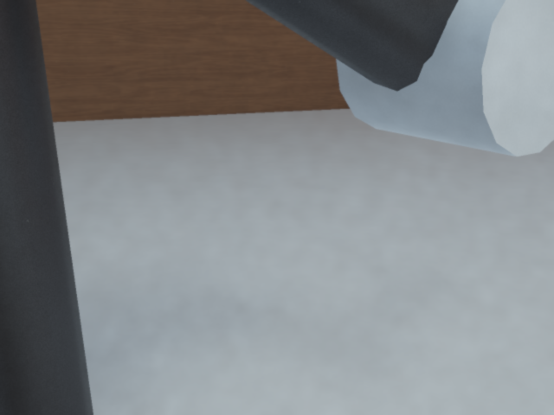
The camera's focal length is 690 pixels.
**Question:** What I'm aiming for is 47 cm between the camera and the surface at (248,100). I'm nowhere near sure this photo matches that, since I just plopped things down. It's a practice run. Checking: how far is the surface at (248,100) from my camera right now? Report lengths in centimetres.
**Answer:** ~280 cm

